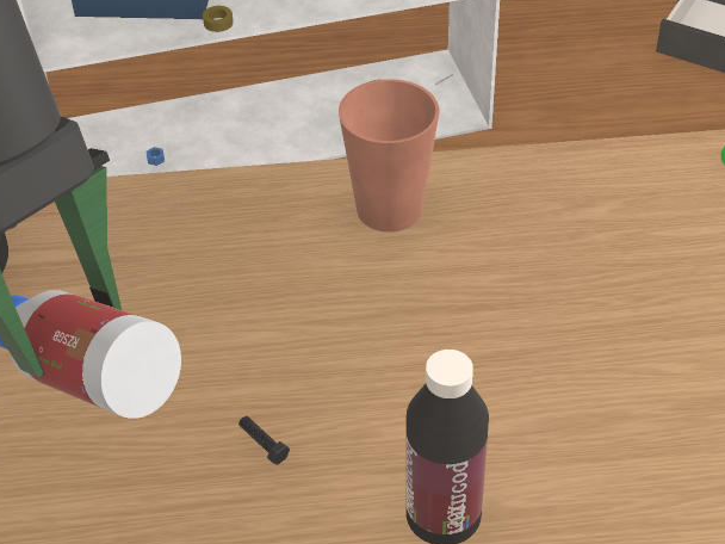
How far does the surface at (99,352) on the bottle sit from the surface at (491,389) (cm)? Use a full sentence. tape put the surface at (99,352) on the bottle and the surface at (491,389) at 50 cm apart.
The segment joining the surface at (99,352) on the bottle and the surface at (491,389) has a length of 50 cm.
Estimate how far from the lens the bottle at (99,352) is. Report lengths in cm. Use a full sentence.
The scene depth at the bottle at (99,352) is 68 cm.
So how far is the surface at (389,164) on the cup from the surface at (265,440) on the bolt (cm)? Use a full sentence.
The vector from the surface at (389,164) on the cup to the surface at (265,440) on the bolt has a length of 28 cm.
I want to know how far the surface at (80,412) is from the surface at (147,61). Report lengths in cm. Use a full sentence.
The segment joining the surface at (80,412) and the surface at (147,61) has a length of 195 cm.
